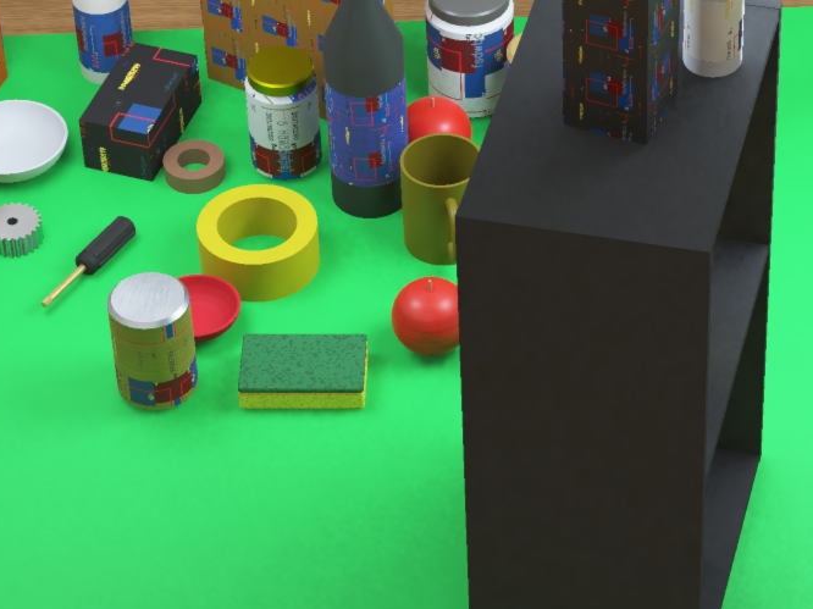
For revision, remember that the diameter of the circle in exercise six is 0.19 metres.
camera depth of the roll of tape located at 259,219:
3.5 metres
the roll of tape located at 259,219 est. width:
0.1 metres
